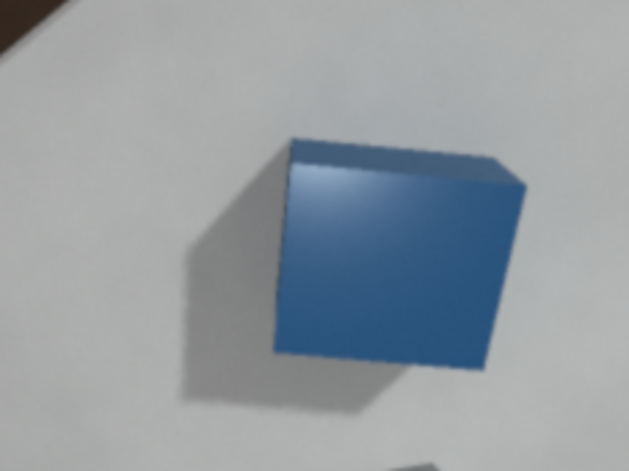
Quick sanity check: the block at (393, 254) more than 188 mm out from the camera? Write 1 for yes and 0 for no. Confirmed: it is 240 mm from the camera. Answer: 1
